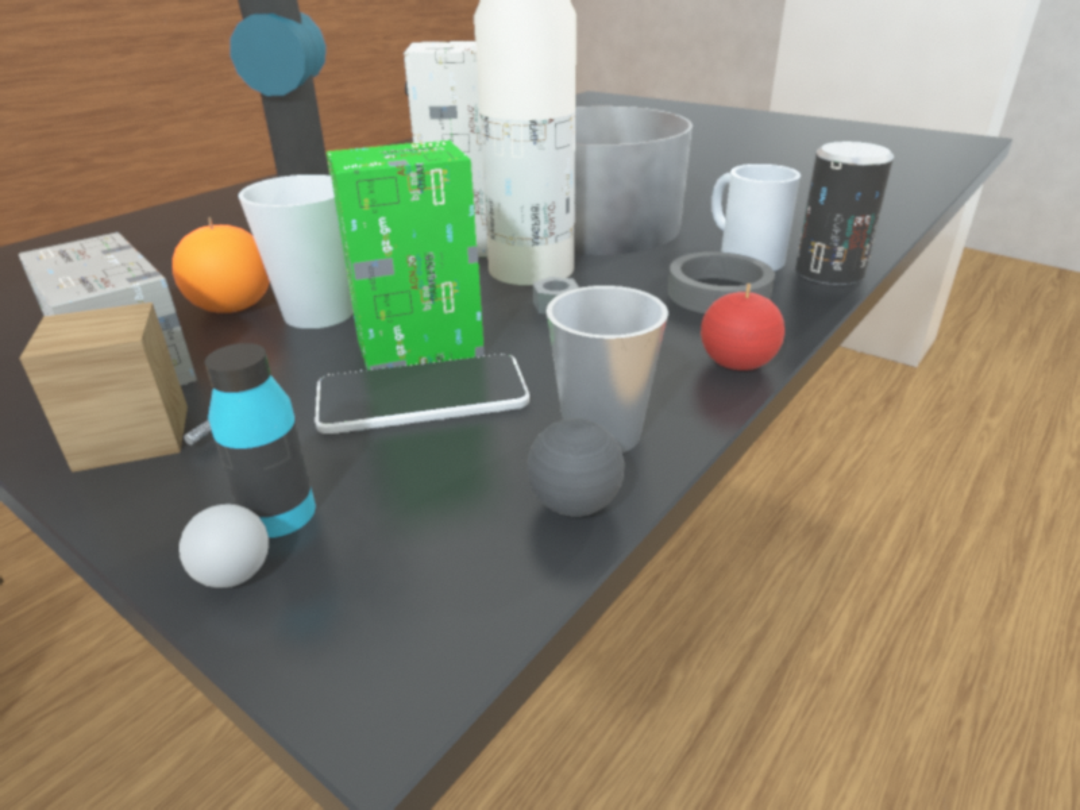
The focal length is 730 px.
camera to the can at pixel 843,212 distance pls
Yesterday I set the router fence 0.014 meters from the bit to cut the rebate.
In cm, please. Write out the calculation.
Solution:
Real size ≈ 6.4 cm
Edge pixels: (806, 207), (877, 220)
Size in the image = √((877 - 806)² + (220 - 207)²) = 72 px
Depth = focal length × real size / size in the image = 730 × 6.4 / 72 = 64.9 cm
